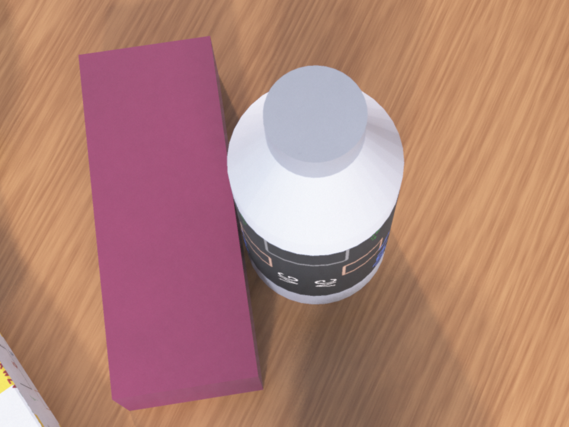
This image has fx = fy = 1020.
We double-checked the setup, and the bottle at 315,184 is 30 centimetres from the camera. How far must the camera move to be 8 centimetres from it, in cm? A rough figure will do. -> 22 centimetres.
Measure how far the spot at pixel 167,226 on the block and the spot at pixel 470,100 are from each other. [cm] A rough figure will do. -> 14 centimetres.
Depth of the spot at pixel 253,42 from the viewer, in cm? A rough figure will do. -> 43 centimetres.
